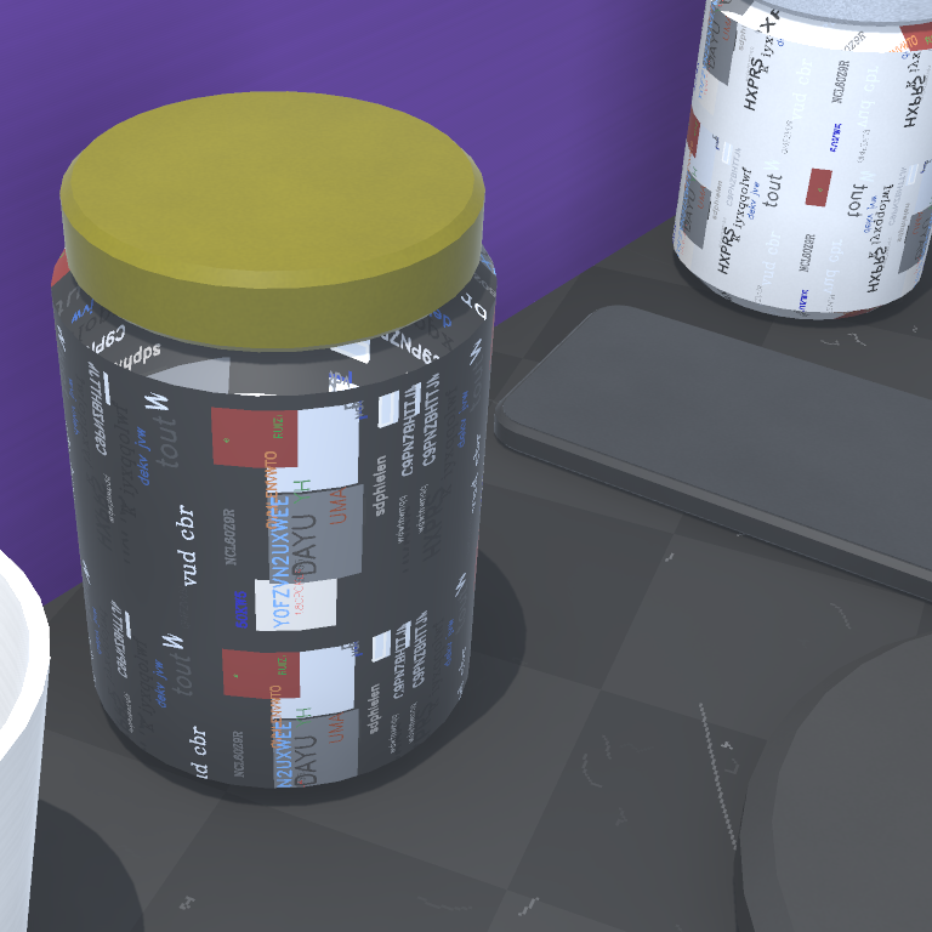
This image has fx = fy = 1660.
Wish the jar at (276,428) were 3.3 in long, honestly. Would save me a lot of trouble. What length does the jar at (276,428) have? Approximately 5.2 in.
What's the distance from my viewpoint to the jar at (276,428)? Approximately 10.7 in.
